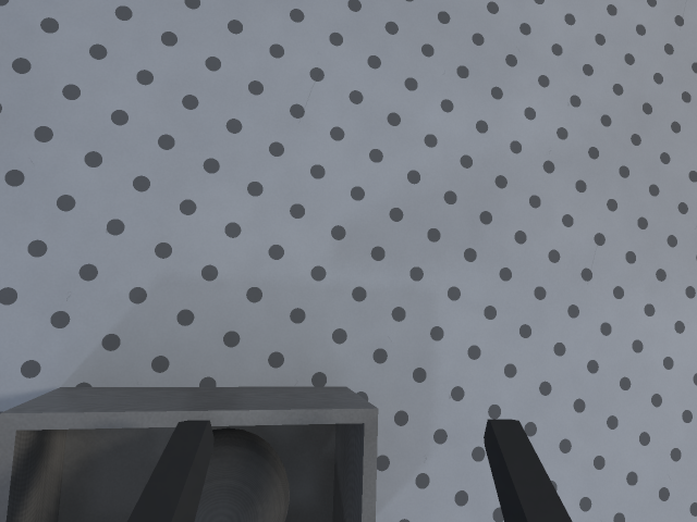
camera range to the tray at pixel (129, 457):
17 cm.
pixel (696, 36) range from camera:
25 cm.
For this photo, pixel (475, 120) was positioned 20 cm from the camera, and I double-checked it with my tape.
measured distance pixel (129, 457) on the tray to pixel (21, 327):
5 cm.
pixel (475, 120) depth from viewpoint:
20 cm.
